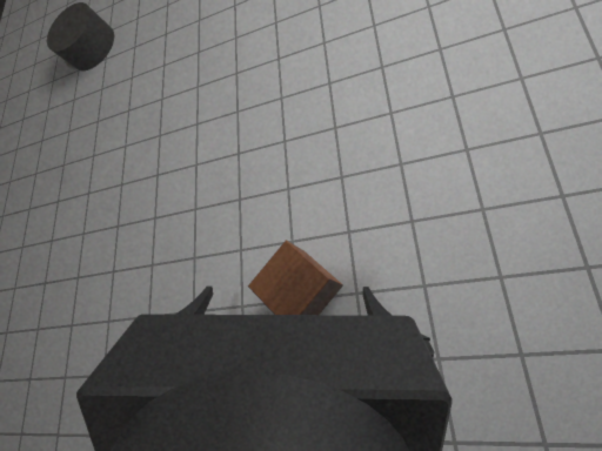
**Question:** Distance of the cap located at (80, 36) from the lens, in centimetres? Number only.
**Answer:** 29.1

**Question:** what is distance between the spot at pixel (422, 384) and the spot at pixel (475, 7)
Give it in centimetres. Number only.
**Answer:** 22.7

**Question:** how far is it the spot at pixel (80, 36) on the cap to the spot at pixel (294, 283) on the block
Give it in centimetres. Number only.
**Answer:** 30.5

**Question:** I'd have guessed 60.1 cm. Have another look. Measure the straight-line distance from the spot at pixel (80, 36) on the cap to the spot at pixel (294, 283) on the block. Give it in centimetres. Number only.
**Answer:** 30.5

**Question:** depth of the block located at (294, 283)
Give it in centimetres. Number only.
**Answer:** 15.8

